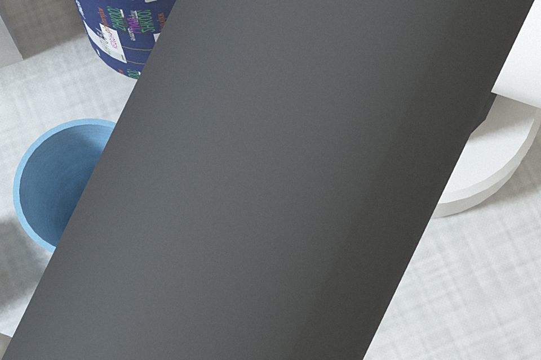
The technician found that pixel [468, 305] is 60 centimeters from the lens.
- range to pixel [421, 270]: 61 centimeters
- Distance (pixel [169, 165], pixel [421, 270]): 38 centimeters
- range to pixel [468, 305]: 60 centimeters
